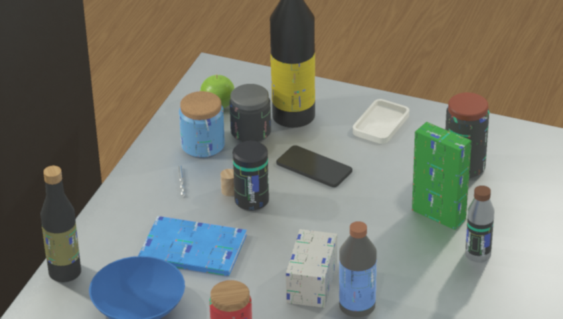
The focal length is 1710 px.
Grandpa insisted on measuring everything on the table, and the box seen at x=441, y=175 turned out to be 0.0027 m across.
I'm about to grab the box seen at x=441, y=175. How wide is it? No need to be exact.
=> That 0.0027 m doesn't fit this picture. I'd estimate 0.1 m.
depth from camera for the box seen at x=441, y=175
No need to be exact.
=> It's roughly 3.1 m from the lens.
